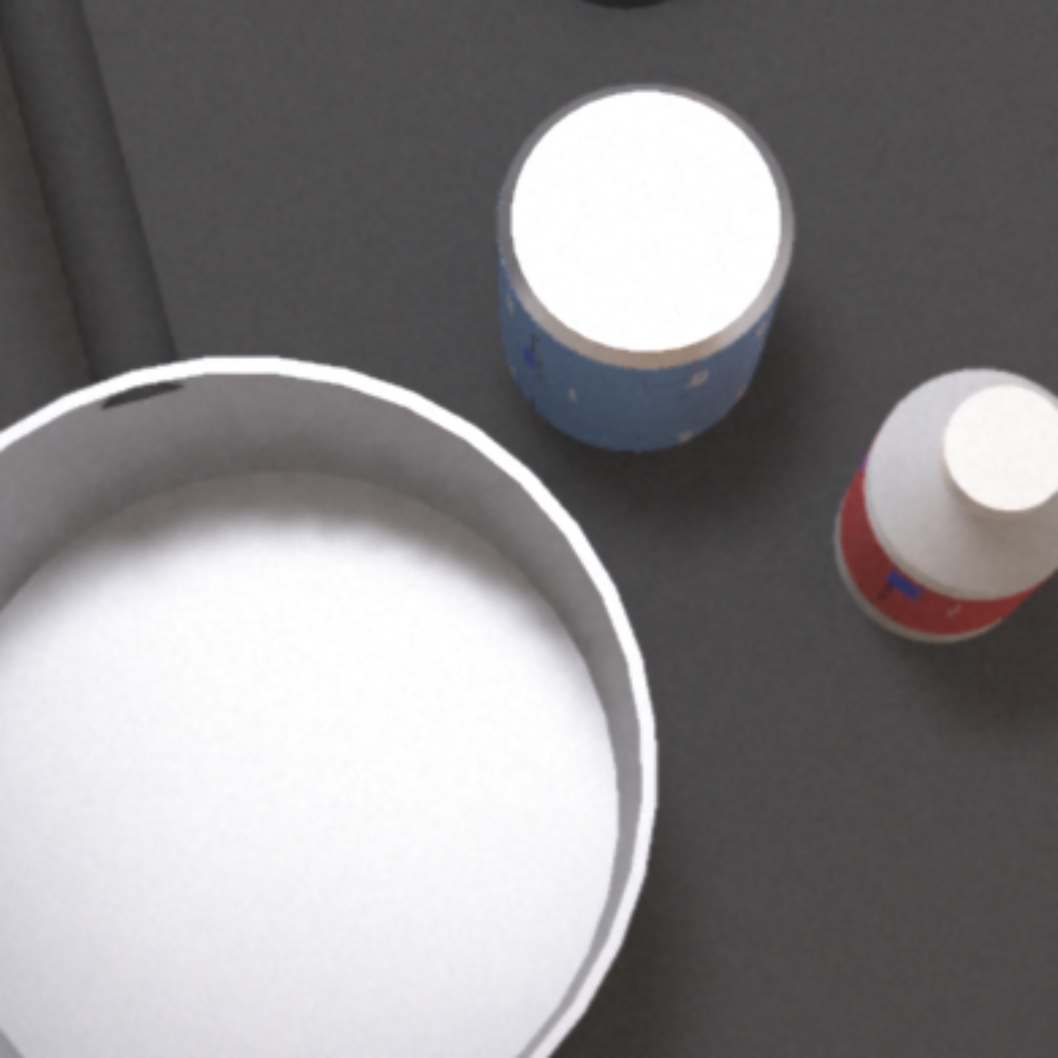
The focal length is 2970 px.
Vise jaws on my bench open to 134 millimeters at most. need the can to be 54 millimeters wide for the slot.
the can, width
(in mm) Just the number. 71
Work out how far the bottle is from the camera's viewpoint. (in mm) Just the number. 713
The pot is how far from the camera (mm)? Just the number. 819
